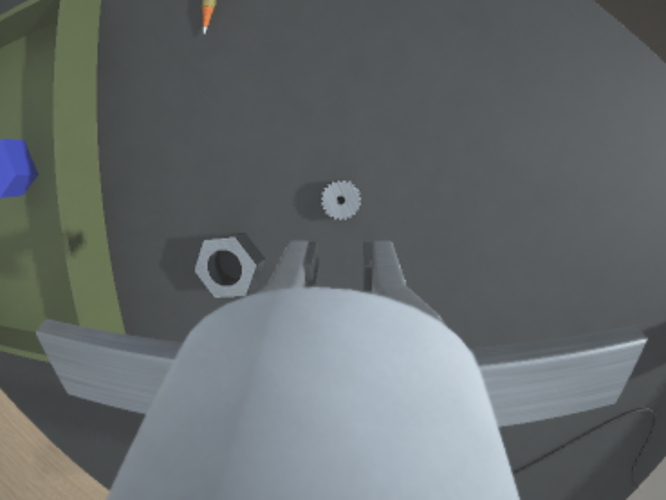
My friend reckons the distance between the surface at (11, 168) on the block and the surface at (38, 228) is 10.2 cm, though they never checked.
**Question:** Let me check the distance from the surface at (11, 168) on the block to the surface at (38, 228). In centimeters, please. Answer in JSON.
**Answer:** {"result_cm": 5.9}

